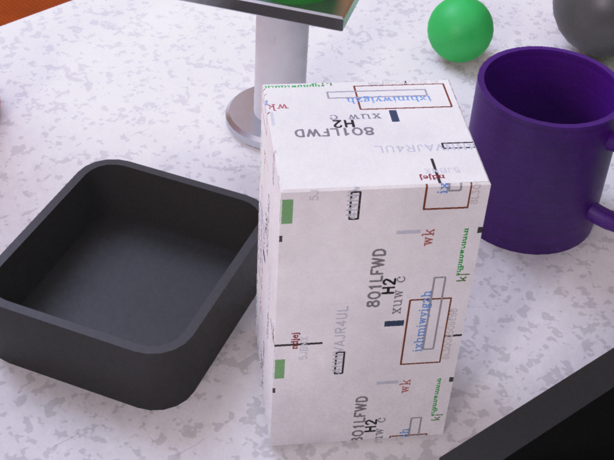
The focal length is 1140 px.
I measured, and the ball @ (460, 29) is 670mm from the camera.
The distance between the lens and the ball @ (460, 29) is 670mm.
